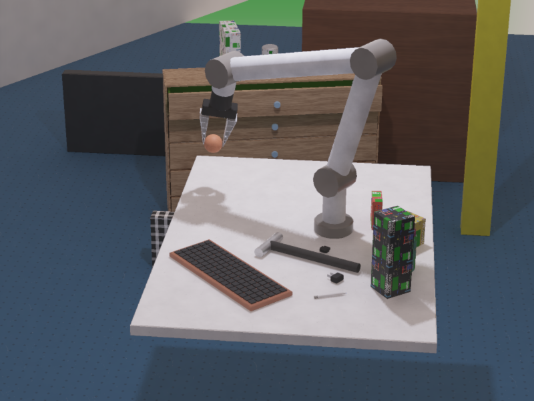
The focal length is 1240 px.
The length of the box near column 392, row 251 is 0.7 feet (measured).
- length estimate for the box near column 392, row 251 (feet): 0.7
